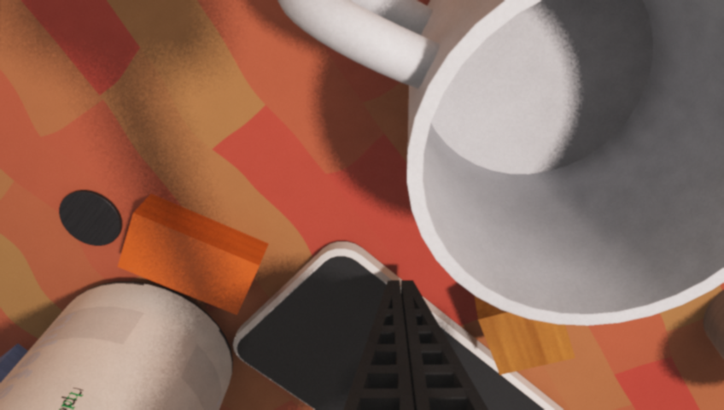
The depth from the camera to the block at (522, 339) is 18.8 cm.
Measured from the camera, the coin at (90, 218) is 20.8 cm away.
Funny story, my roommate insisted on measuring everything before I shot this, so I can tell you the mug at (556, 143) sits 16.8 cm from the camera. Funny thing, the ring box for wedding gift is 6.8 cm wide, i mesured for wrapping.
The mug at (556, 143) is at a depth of 16.8 cm.
